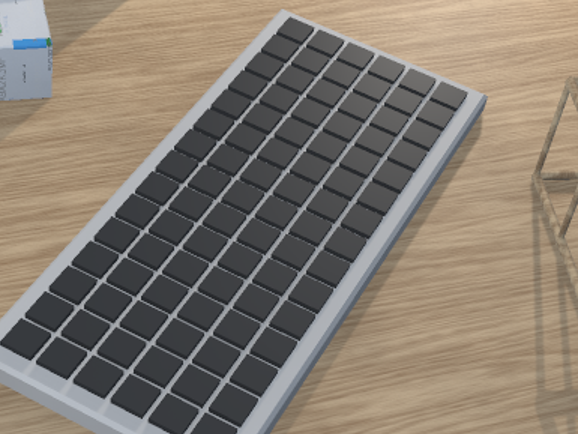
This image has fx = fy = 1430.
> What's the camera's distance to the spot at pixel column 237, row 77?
approx. 76.9 cm
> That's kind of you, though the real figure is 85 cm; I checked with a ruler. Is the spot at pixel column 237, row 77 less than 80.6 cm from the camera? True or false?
false
